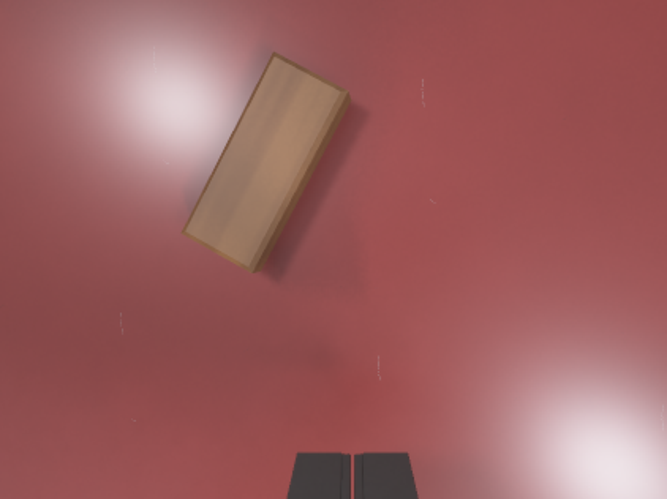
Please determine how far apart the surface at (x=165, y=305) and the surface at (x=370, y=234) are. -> 0.059 m
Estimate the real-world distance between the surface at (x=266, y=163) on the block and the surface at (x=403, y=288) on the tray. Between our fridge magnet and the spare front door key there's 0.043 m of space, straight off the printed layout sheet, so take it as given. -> 0.047 m
